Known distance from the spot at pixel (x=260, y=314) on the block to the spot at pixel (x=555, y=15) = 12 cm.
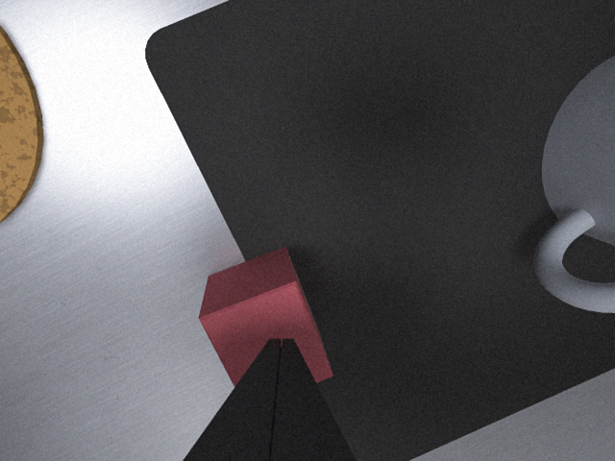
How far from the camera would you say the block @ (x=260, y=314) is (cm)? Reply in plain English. The depth is 9 cm.
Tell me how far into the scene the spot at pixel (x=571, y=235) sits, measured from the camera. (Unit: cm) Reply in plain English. That's 11 cm.
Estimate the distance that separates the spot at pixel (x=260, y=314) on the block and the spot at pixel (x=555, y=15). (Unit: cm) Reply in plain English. I get 12 cm.
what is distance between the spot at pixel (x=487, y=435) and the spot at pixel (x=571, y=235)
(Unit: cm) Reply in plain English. 10 cm
